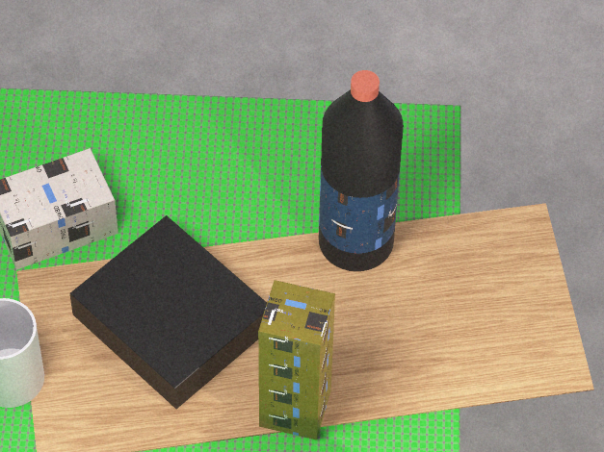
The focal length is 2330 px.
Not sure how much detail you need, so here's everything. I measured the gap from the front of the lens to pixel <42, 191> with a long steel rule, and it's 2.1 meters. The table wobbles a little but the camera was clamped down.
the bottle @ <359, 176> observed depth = 1.99 meters.
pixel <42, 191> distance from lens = 2.1 meters.
